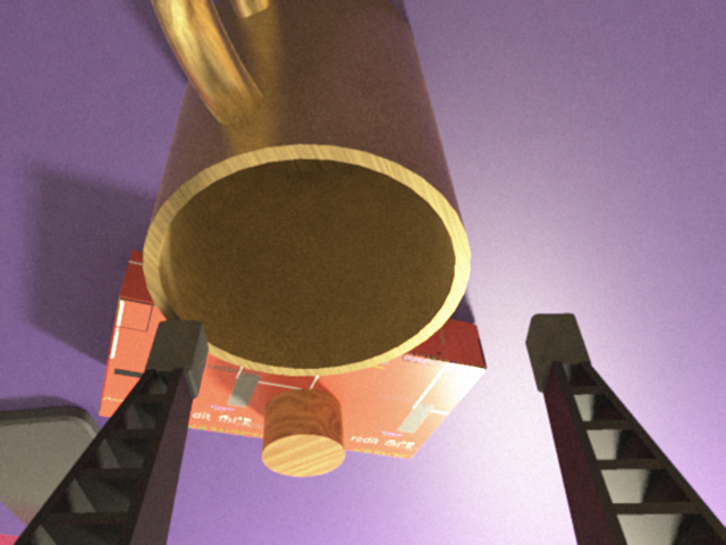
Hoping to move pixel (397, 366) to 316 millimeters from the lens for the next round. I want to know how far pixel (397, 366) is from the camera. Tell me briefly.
Somewhere near 262 millimeters.
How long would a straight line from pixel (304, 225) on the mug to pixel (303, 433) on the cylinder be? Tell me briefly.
Looks like 98 millimeters.
